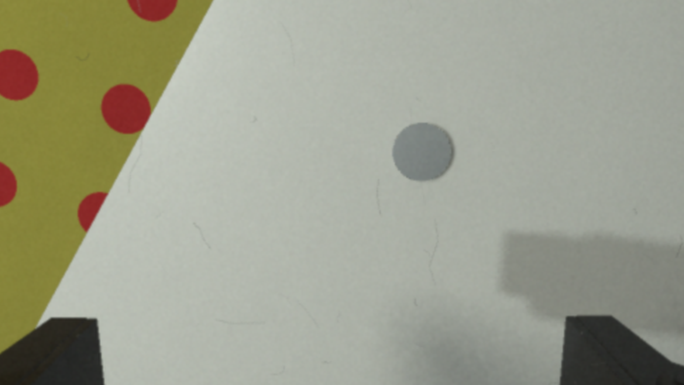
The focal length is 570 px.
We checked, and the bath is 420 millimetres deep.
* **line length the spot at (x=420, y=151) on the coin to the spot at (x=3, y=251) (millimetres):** 170
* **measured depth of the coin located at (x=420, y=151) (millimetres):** 214
